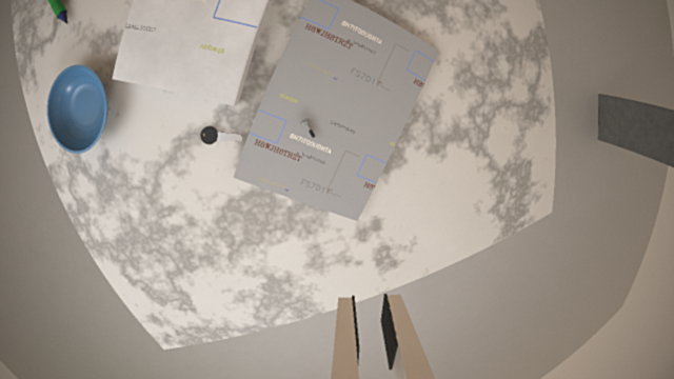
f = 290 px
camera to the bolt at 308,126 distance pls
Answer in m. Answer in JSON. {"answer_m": 0.272}
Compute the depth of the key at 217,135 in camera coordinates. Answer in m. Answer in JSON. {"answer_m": 0.27}
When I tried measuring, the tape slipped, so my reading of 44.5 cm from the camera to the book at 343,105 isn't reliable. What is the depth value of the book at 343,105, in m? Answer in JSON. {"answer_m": 0.277}
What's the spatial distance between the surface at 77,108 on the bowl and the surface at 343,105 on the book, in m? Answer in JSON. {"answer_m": 0.309}
